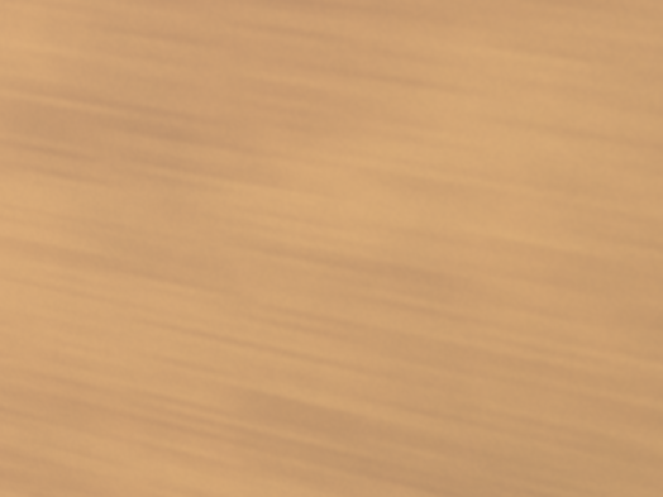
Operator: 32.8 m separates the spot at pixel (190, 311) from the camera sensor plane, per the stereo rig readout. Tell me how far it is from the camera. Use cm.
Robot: About 32.8cm, going by the photo. Is 32.8 m a typo?
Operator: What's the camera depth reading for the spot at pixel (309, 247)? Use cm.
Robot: 31.1cm
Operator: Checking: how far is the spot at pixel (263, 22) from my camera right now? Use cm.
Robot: 29.7cm
